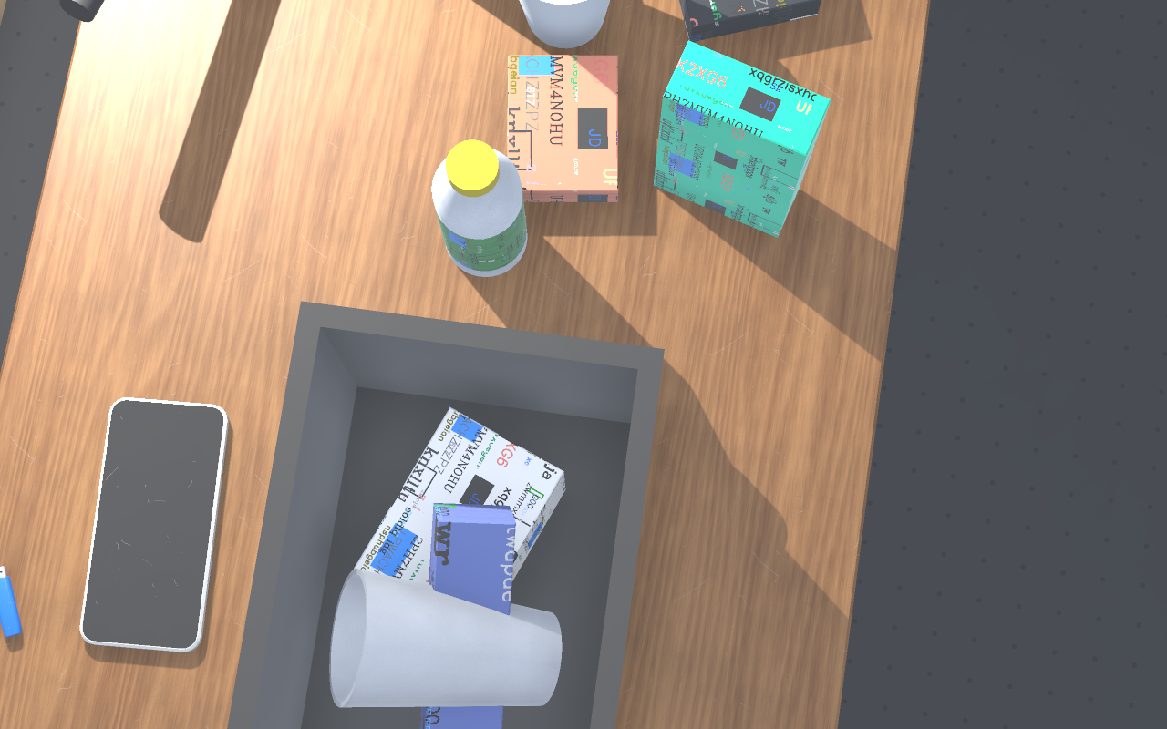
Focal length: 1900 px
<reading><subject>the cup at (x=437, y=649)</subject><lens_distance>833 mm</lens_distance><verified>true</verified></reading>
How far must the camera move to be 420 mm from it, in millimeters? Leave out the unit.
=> 413
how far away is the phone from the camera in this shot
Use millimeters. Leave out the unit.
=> 962
